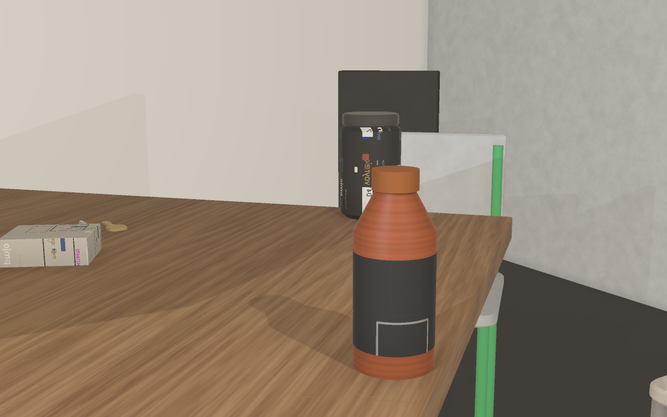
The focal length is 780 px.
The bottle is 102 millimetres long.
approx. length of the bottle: 102 millimetres
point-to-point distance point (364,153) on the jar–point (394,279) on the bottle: 371 millimetres
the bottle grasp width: 40 millimetres
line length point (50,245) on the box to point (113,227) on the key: 129 millimetres
